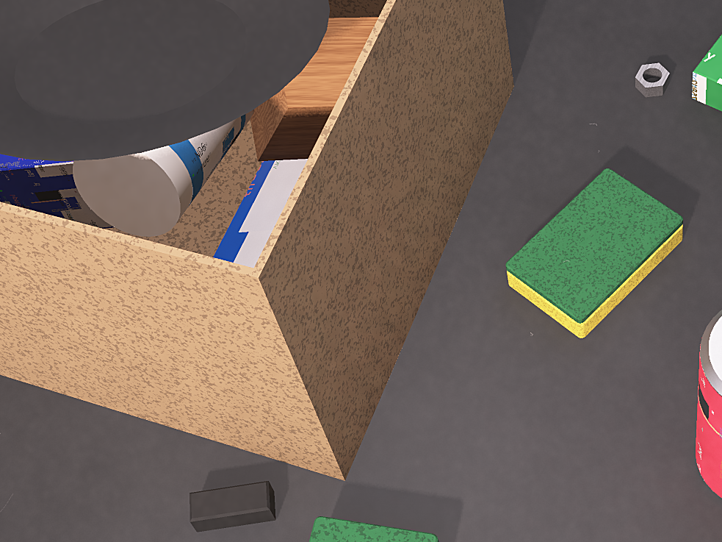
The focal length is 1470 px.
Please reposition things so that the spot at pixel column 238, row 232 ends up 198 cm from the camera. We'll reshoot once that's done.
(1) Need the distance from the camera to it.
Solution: 90 cm.
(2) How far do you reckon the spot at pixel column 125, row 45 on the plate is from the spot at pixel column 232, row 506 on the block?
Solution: 27 cm.
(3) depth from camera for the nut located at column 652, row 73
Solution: 96 cm.
